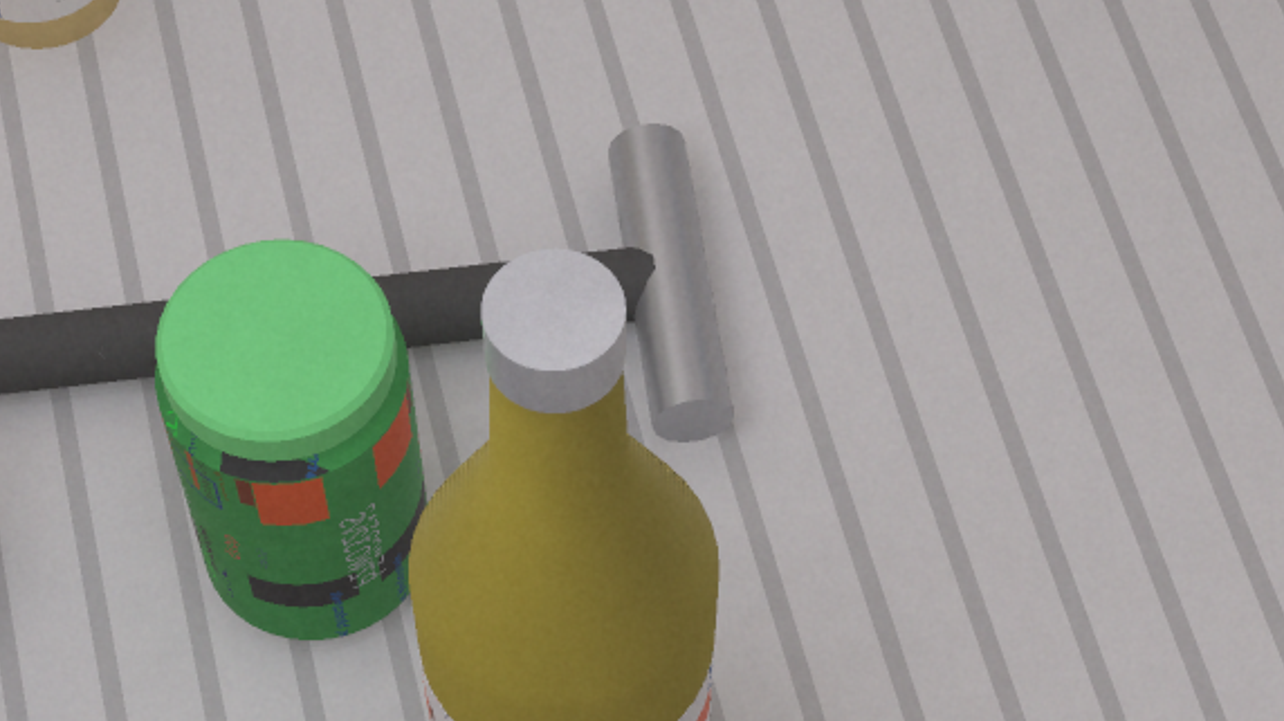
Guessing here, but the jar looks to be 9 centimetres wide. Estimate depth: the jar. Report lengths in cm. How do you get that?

Physical size ≈ 7.0 cm
Edge pixels: (179, 468), (414, 410)
Apparent size = √((414 − 179)² + (468 − 410)²) = 242 px
Focal length ≈ 2720 px
Depth = focal length × physical size / apparent size = 2720 × 7.0 / 242 = 78.7 cm
